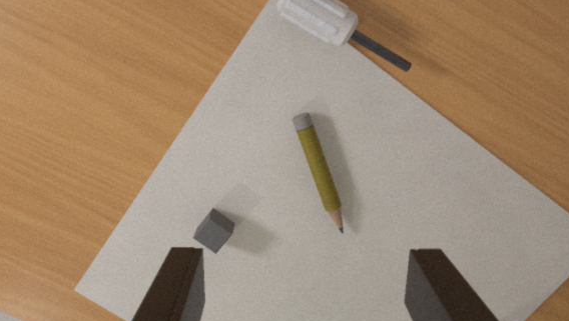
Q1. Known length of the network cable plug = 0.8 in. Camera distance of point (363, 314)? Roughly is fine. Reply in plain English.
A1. Around 15 in.

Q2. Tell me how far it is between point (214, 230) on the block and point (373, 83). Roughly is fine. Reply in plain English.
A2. I'd say 6 in.

